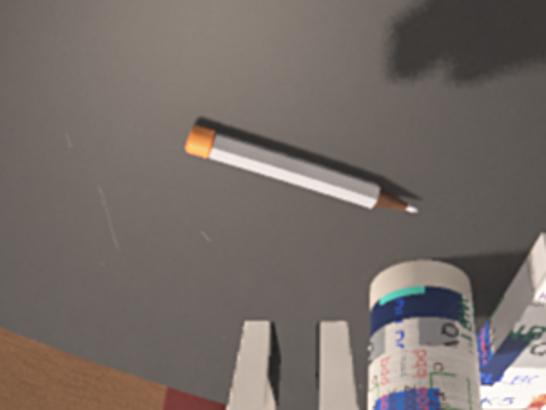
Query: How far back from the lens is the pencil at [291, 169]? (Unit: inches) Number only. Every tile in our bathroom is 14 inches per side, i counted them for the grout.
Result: 8
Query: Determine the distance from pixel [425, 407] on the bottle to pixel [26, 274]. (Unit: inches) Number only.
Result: 9.6
